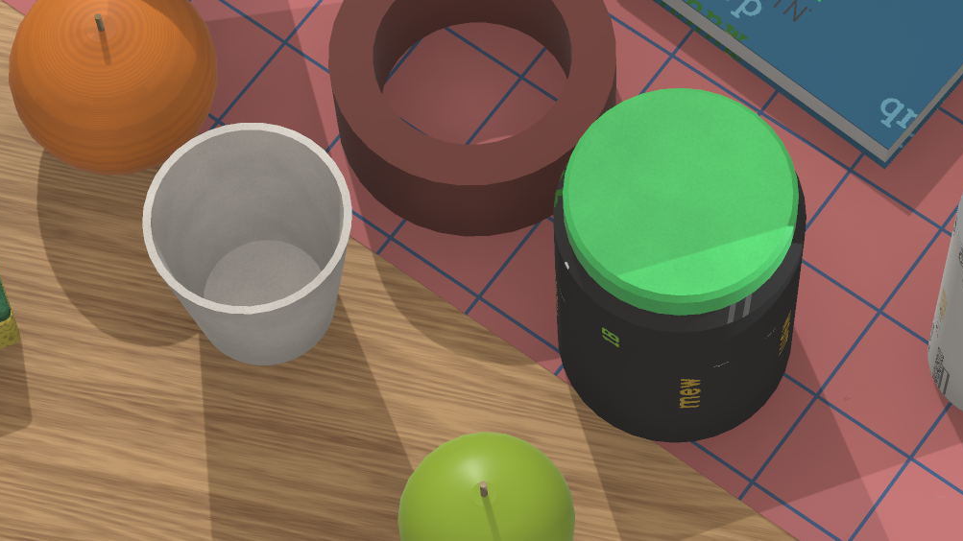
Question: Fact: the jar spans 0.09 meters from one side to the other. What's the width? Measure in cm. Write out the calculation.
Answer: Physical size = 9.0 cm (given)
Answer: 9.0 cm
